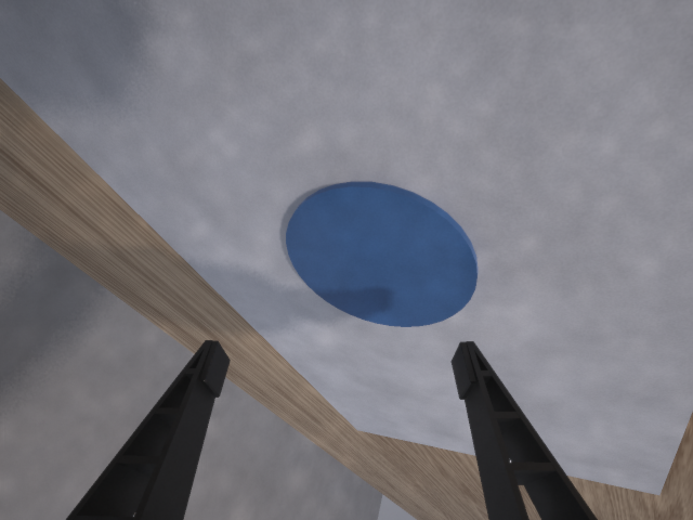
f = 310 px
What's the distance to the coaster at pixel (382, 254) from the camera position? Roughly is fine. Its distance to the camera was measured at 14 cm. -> 14 cm
